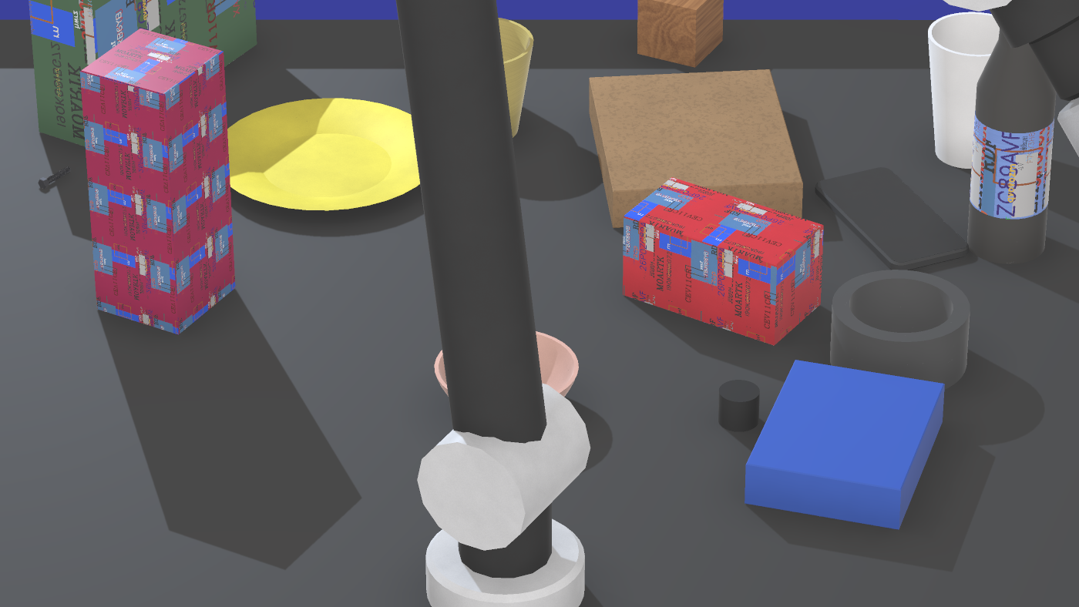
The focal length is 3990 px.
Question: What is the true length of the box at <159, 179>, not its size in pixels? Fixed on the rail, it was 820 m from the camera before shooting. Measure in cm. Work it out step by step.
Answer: 820 m can't be right, so I'll go by the picture.
Distance ≈ 296.3 cm
Edge pixels: (150, 31), (165, 329)
Size in pixels = √((165 − 150)² + (329 − 31)²) = 298 px
True size = distance × size in pixels ÷ focal length = 296.3 × 298 ÷ 3990 = 22.1 cm
